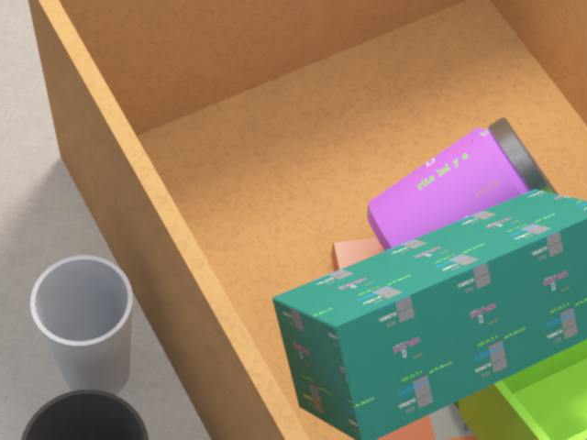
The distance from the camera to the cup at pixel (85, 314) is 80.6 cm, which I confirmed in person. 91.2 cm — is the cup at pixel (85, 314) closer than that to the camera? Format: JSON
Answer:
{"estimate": true}
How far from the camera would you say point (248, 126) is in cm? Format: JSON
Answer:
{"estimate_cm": 92.2}
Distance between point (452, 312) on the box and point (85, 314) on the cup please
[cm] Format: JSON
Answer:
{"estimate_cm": 26.3}
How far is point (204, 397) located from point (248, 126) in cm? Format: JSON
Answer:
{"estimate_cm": 22.5}
